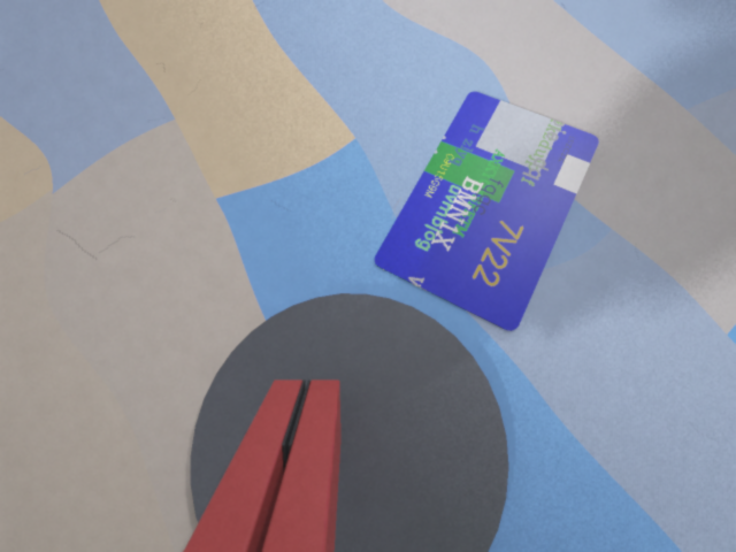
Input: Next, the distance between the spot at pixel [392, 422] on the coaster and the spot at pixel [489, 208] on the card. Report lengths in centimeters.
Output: 8.2 cm
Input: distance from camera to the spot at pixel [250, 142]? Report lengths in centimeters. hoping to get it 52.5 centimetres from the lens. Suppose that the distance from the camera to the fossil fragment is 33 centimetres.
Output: 16.1 cm
